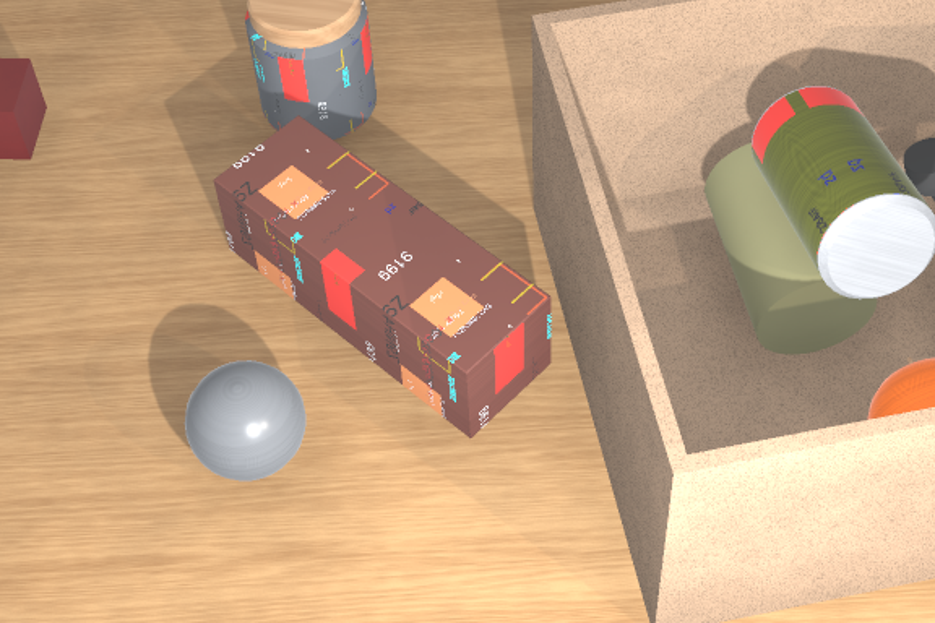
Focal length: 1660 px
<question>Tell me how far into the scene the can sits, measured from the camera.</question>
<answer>Seen from the camera, the can lies at a depth of 857 mm.</answer>
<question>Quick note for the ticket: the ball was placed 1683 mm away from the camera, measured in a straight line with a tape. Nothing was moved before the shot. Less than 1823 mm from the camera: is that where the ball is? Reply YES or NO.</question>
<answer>YES</answer>
